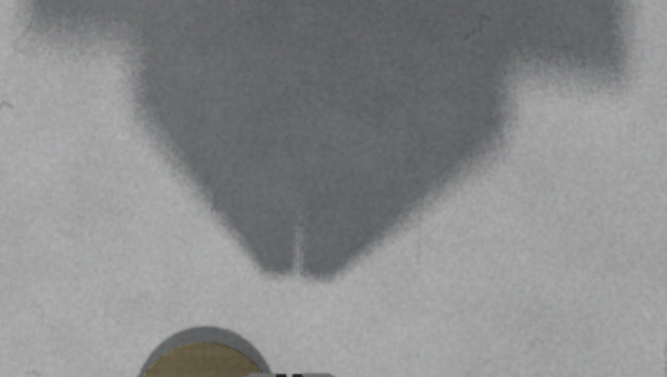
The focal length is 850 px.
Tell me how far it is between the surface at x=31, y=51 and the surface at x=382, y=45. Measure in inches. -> 2.5 inches
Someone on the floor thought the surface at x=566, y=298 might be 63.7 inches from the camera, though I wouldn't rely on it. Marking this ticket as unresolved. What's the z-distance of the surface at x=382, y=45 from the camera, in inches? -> 6 inches
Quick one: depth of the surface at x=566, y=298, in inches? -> 5.7 inches
